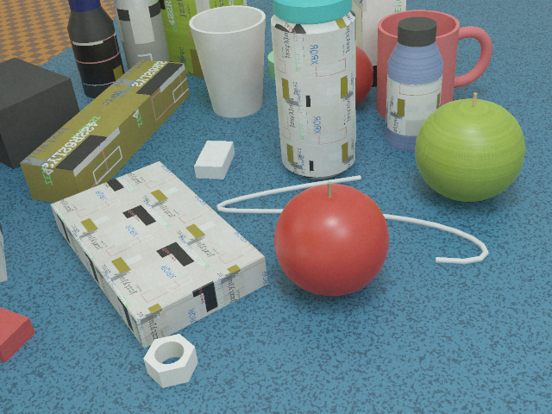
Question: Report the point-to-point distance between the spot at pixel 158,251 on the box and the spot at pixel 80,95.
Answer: Close to 0.326 meters.

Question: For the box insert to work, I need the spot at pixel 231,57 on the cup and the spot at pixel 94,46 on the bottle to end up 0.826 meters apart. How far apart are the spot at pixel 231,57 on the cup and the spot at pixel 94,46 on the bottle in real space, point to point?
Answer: I'd say 0.157 meters.

